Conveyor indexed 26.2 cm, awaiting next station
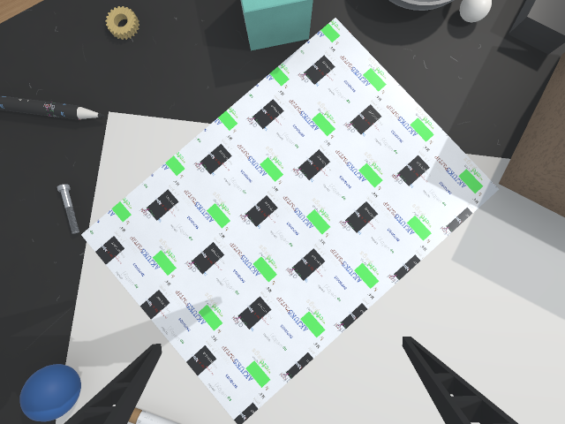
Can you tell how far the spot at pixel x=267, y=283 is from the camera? Around 29.6 cm
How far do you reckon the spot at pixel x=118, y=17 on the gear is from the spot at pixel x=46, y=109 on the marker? Around 10.5 cm
